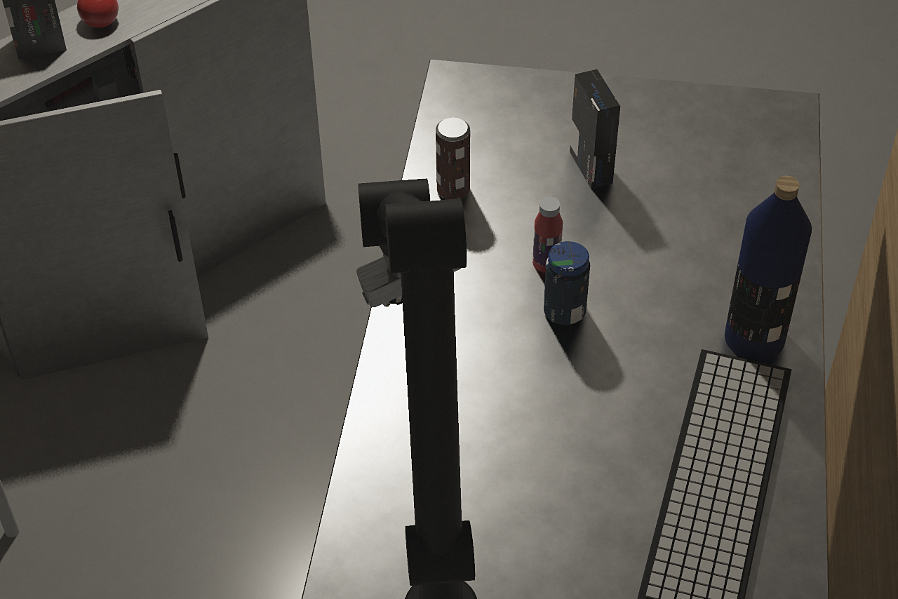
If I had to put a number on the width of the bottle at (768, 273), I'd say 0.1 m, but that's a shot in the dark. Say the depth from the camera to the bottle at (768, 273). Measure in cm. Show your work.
True size ≈ 8.7 cm
Opposite edges: (738, 260), (800, 275)
Size in the image = √((800 − 738)² + (275 − 260)²) = 64 px
Focal length ≈ 1560 px
Distance = focal length × true size ÷ size in the image = 1560 × 8.7 ÷ 64 = 212.1 cm
